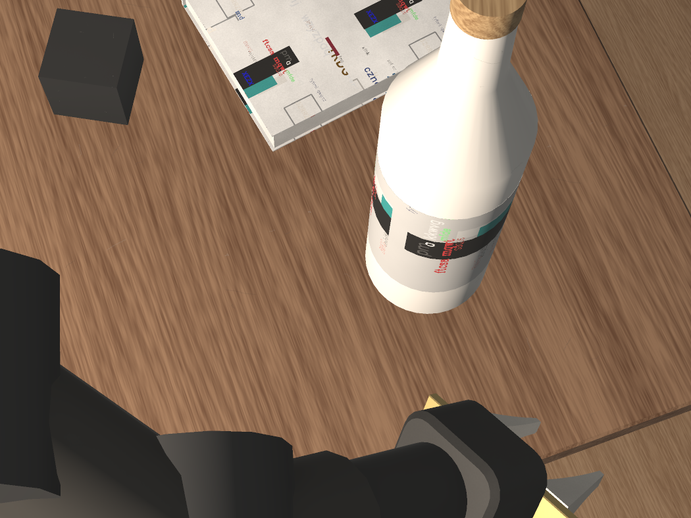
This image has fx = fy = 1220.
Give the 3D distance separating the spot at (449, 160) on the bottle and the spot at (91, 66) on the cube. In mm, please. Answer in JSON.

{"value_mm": 287}

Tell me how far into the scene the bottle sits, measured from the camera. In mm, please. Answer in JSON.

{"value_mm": 568}

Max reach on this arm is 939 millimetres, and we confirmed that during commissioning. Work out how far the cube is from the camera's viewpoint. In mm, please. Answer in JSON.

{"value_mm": 762}

